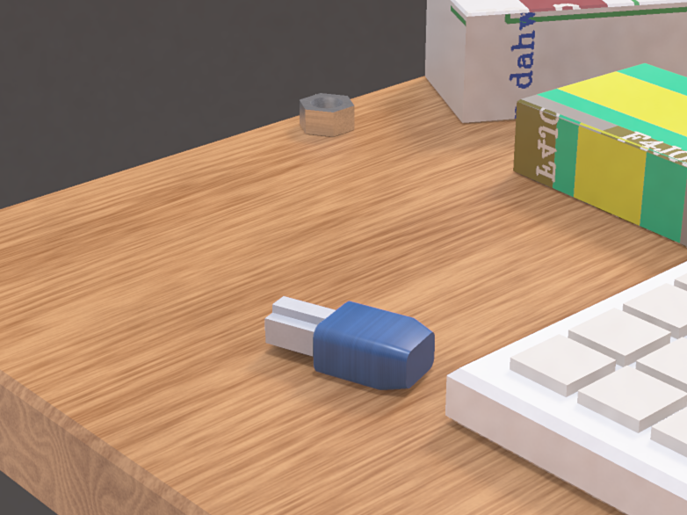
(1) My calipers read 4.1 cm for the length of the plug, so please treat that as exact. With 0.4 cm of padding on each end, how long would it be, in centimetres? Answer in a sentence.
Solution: That comes to 4.9 cm.
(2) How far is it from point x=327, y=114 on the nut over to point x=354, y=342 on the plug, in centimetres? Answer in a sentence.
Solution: It comes to 15.8 cm.
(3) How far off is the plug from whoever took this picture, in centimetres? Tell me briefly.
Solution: 36.1 cm from the camera.
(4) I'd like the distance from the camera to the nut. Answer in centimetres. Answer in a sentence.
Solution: The depth is 50.4 cm.
